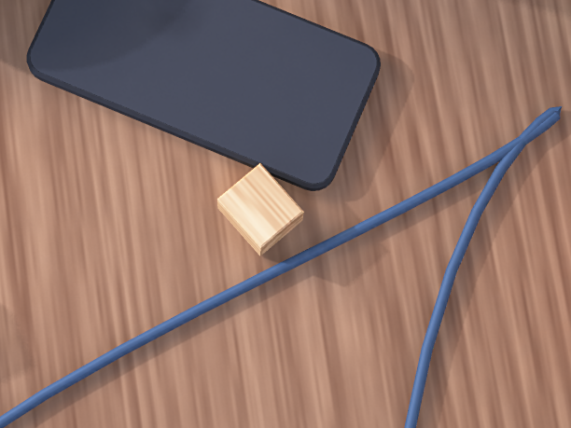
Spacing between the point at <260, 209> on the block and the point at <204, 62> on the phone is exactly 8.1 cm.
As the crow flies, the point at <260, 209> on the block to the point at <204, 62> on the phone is 8.1 cm.
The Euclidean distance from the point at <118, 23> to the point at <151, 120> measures 5.2 cm.
